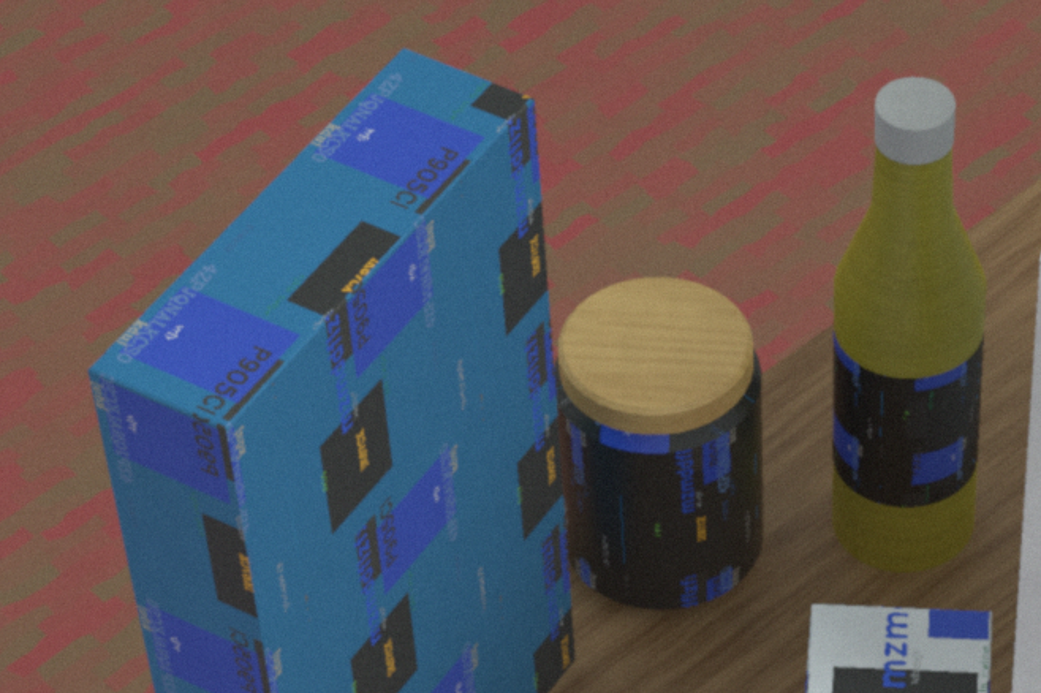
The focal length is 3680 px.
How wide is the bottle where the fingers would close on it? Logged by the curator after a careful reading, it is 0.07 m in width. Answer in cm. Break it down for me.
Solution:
Actual size ≈ 7.0 cm (as stated)
So the width is 7.0 cm.
